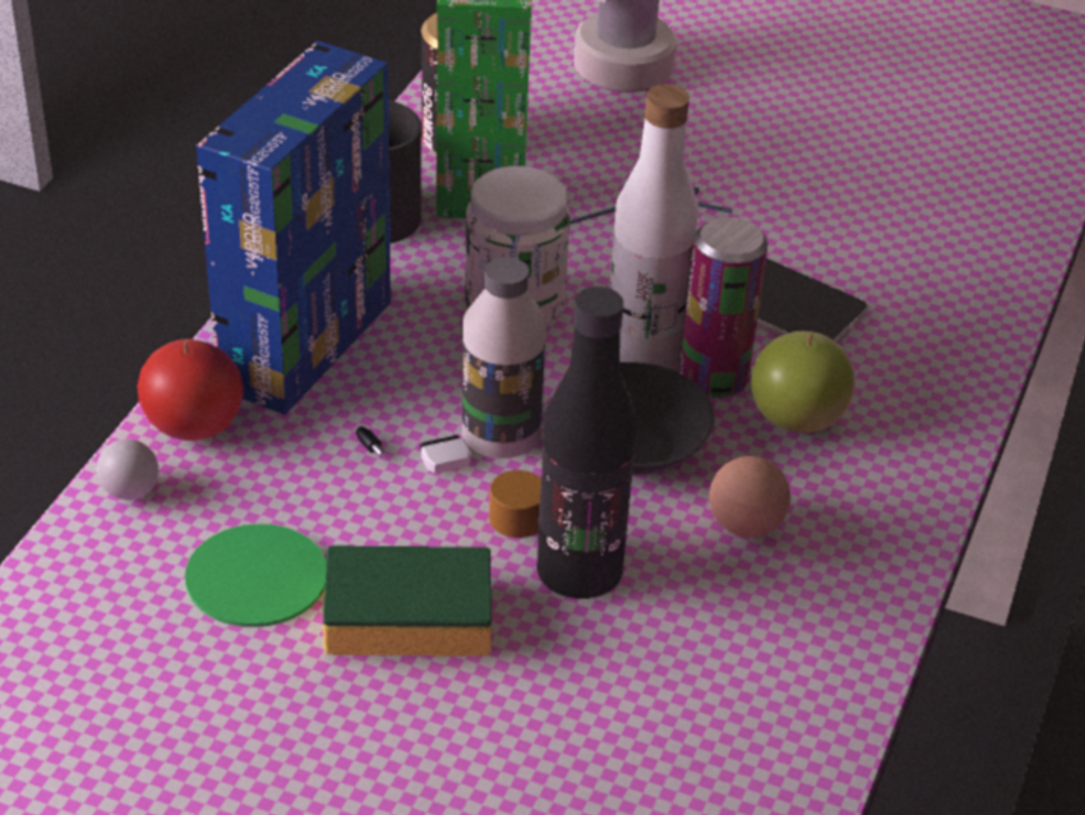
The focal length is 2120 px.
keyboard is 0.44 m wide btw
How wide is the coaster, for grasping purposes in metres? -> Around 0.09 m, I'd say.
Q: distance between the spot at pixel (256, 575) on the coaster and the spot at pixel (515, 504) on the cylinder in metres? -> Around 0.18 m.
